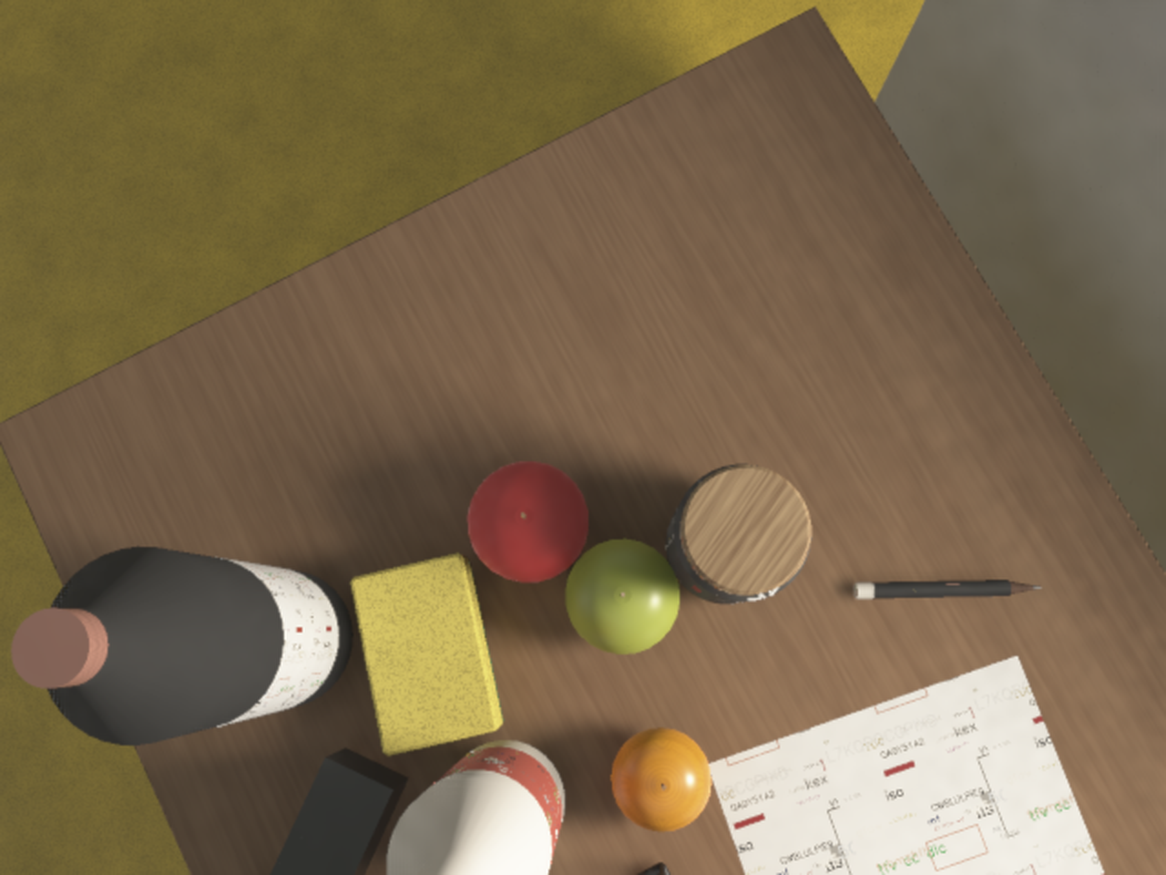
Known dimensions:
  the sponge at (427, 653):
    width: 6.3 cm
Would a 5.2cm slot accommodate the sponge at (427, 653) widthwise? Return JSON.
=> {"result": false}
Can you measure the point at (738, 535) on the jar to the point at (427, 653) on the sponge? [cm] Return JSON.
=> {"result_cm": 18.2}
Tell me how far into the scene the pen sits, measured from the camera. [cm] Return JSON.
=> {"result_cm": 61.2}
